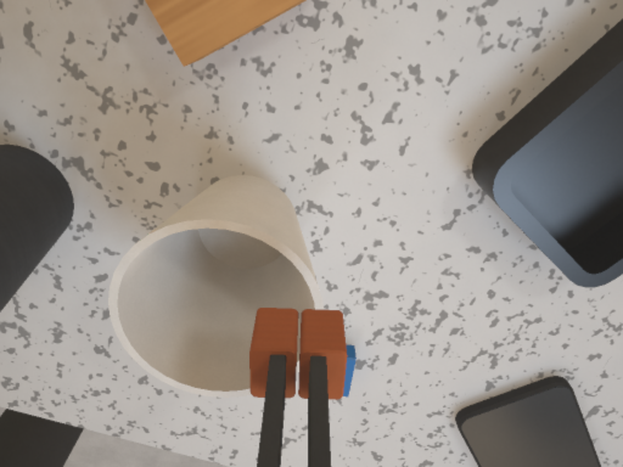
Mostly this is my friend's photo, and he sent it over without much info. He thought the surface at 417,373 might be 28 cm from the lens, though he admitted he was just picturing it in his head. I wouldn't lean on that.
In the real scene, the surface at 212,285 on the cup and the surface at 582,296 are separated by 19.4 cm, point to point.
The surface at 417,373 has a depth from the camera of 26.8 cm.
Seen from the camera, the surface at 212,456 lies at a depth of 29.7 cm.
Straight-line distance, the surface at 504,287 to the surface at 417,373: 7.1 cm.
